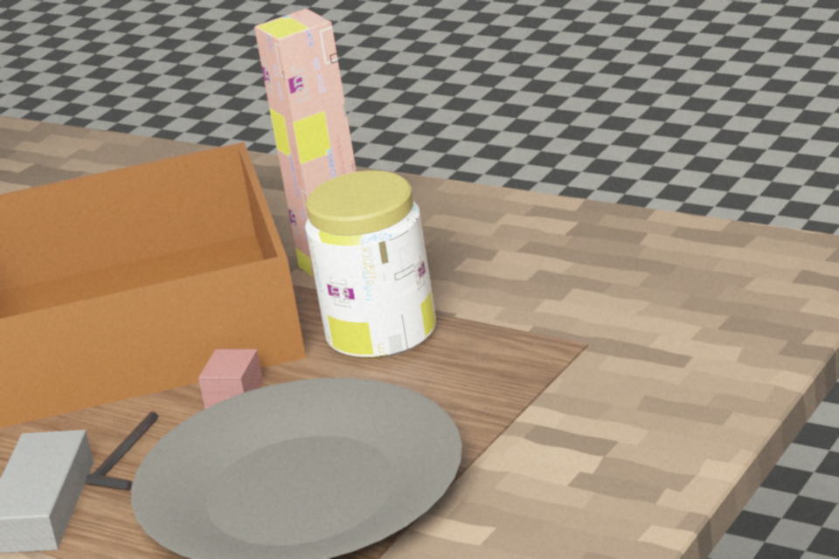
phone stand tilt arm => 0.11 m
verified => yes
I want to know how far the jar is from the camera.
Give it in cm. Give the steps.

Actual span ≈ 13.4 cm
Opposite edges: (354, 172), (385, 357)
Span in the image = √((385 − 354)² + (357 − 172)²) = 188 px
Focal length ≈ 2160 px
Depth = focal length × actual span / span in the image = 2160 × 13.4 / 188 = 154.0 cm
